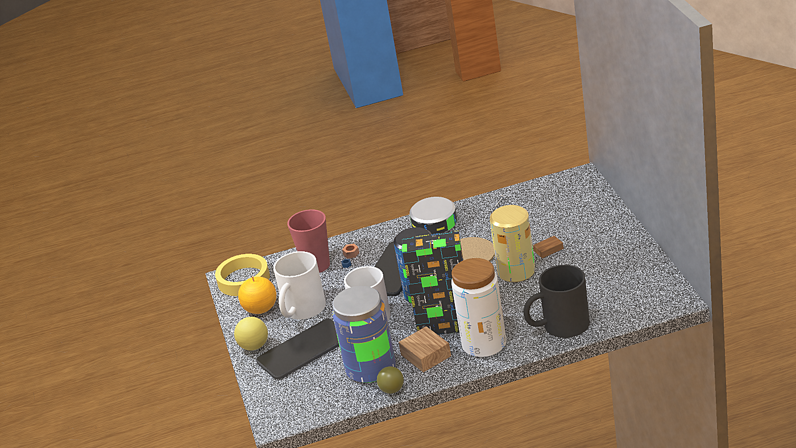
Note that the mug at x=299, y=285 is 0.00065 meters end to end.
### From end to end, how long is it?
It looks closer to 0.12 meters, so I'd double-check that 0.00065 meters.

